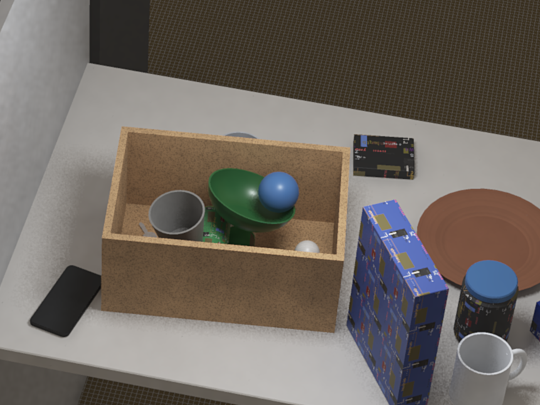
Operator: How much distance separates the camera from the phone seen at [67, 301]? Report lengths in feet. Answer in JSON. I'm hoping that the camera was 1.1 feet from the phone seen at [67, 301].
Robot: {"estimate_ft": 10.7}
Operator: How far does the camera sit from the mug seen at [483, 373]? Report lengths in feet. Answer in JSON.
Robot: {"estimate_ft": 10.2}
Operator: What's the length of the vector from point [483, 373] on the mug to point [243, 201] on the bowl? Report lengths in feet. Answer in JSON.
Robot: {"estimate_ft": 1.7}
